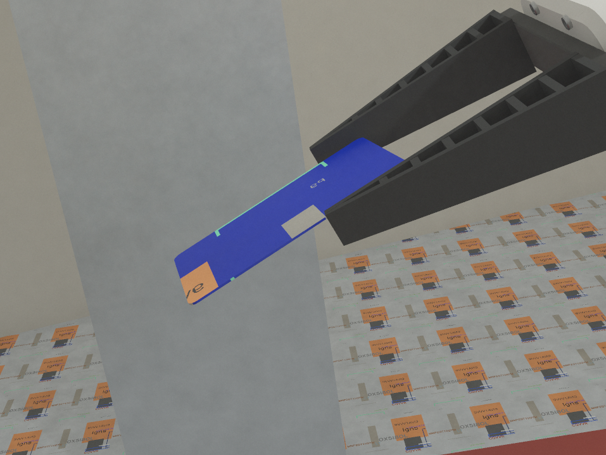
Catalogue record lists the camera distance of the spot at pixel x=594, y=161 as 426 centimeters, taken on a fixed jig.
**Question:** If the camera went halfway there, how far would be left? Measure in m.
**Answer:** 2.13

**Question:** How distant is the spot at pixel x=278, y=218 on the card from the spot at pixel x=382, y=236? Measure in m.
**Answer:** 3.686

